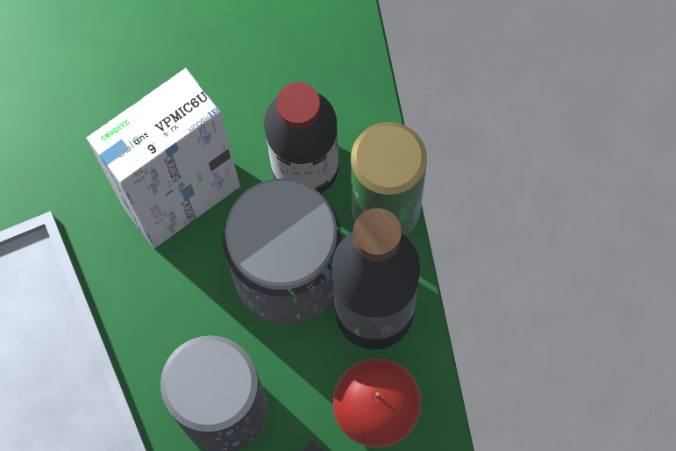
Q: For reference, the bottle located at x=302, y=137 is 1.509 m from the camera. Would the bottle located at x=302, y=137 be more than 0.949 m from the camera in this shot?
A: yes
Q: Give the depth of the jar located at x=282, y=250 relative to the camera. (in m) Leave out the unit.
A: 1.476
